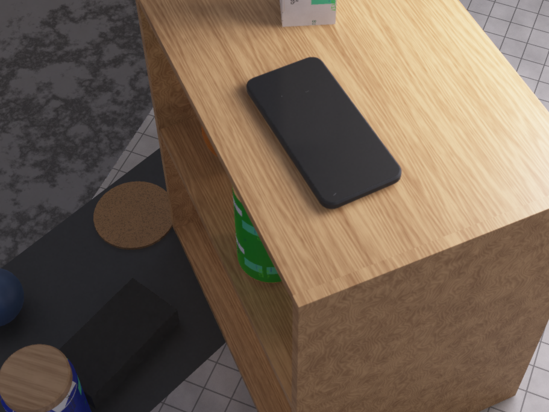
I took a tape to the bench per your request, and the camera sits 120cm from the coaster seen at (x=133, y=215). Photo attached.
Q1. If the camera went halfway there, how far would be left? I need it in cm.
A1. 60cm

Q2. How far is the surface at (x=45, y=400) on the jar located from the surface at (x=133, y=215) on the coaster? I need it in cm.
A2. approx. 33cm

